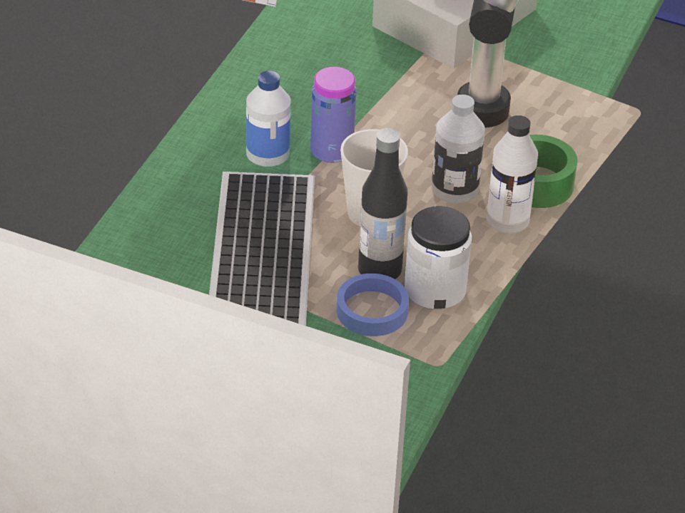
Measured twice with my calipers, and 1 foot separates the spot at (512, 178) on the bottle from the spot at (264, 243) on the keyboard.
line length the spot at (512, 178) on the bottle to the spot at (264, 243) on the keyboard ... 1 foot
